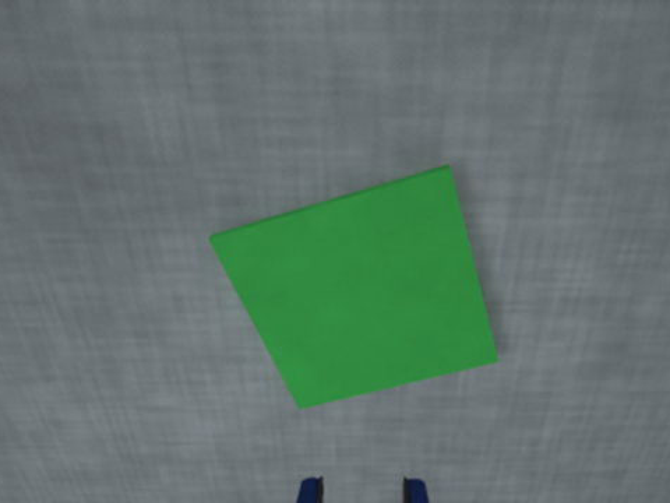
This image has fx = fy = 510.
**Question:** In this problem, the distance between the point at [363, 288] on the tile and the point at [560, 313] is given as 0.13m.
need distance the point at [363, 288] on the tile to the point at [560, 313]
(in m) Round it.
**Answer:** 0.13m.

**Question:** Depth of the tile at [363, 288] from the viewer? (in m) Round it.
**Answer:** 0.31m.

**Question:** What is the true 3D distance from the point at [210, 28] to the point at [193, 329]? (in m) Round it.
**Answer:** 0.19m.

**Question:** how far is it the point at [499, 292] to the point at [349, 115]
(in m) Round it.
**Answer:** 0.14m.

